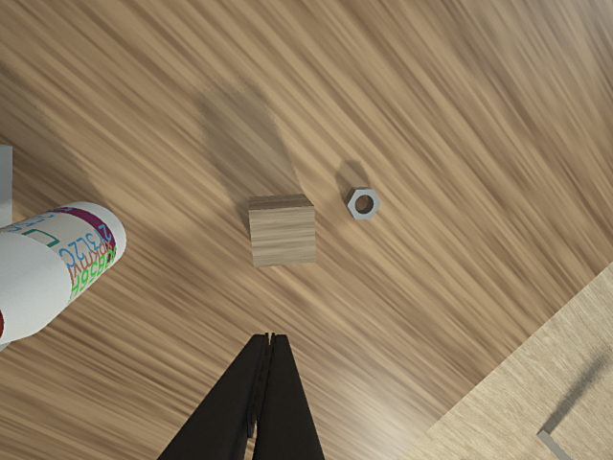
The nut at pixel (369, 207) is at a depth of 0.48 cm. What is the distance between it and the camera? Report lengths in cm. I think there's been a mix-up: it looks like 20.5 cm, not 0.48 cm.
